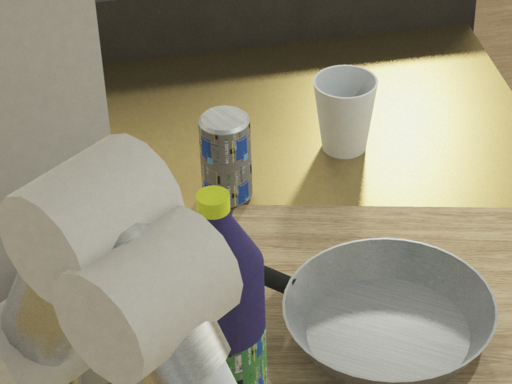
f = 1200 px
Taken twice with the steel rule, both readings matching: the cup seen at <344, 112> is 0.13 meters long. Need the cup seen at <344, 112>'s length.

0.13 meters

